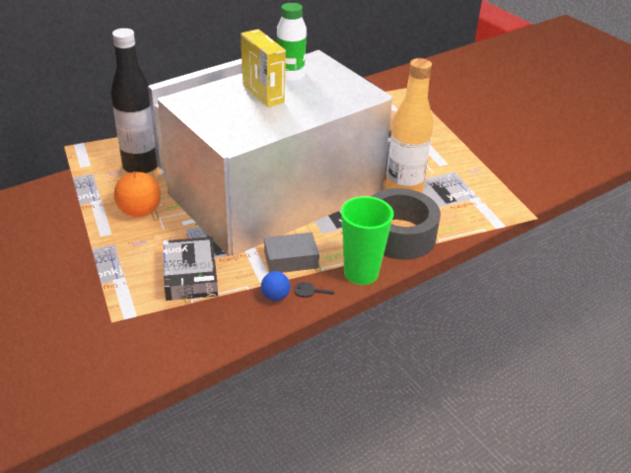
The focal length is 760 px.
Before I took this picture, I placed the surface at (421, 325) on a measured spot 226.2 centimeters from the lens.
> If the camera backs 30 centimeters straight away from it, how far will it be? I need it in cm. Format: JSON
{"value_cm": 256.2}
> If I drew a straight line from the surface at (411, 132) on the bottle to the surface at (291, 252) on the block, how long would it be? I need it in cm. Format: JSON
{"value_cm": 25.2}
